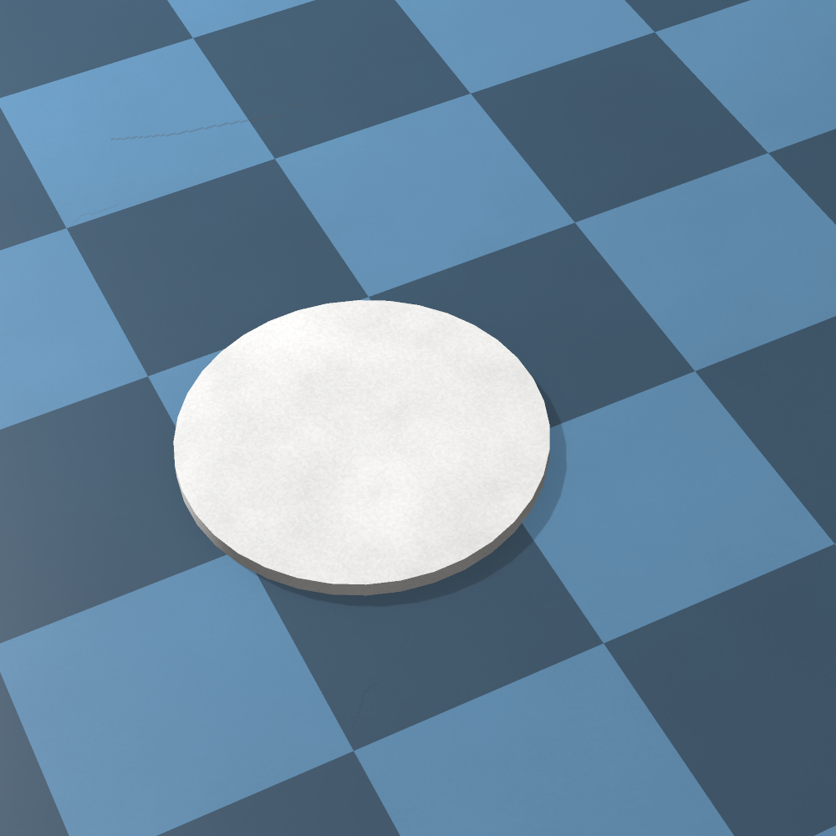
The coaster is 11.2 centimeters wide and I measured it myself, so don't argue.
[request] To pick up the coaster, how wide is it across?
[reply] 11.2 centimeters
